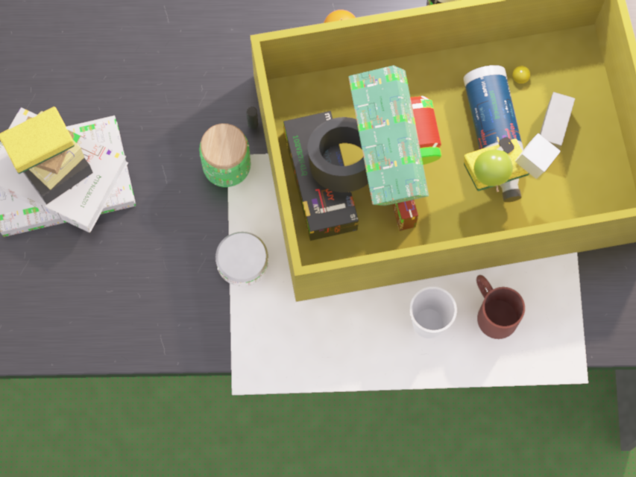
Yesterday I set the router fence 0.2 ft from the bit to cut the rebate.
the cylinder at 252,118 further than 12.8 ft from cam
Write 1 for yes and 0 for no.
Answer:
0
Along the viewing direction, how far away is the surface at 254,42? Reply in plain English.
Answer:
The z-distance from the camera to the surface at 254,42 is 8 ft.
